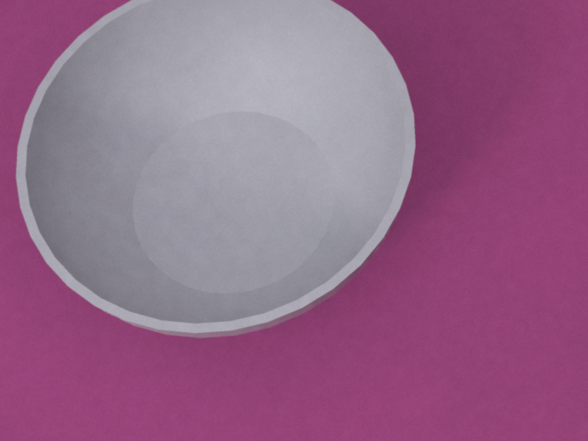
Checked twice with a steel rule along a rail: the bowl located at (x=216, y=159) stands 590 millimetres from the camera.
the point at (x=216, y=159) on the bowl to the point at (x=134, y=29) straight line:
50 millimetres
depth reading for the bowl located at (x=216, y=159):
590 millimetres
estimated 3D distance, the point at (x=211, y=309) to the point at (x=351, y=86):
85 millimetres
